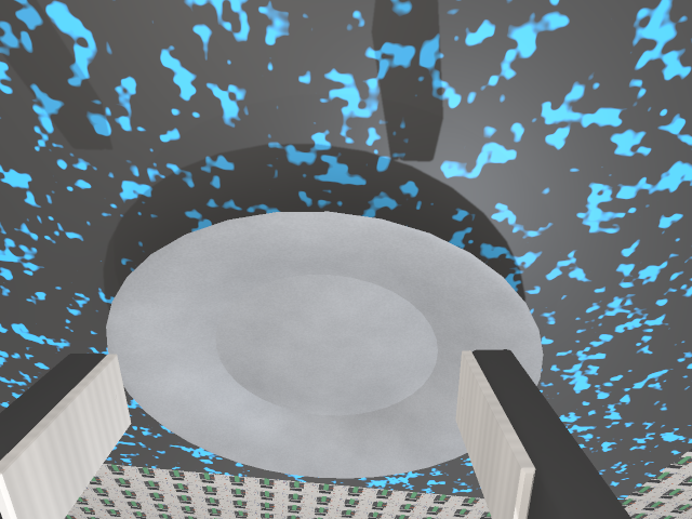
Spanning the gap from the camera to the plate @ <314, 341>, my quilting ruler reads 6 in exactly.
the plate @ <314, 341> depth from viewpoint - 6 in
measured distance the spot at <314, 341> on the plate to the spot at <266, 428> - 2 in
